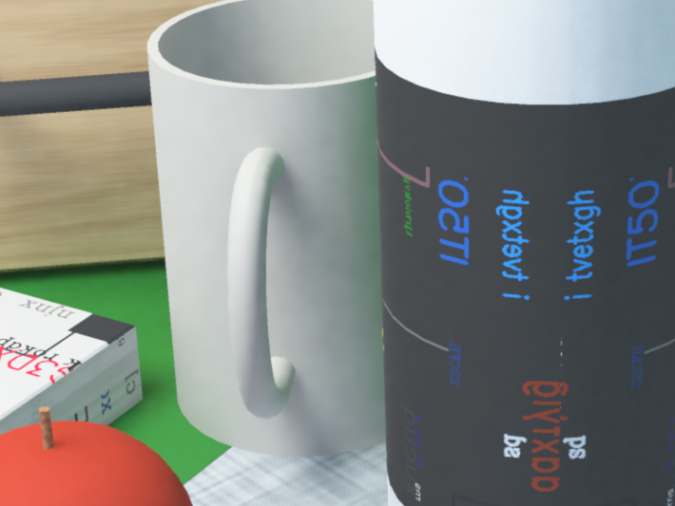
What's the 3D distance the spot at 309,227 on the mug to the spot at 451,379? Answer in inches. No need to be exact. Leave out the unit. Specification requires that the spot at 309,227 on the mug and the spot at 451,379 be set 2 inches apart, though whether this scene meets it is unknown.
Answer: 4
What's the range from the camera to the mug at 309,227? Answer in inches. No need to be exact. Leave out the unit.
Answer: 20
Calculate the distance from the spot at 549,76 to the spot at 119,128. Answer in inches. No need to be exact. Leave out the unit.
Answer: 11
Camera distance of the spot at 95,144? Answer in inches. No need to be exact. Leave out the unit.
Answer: 25
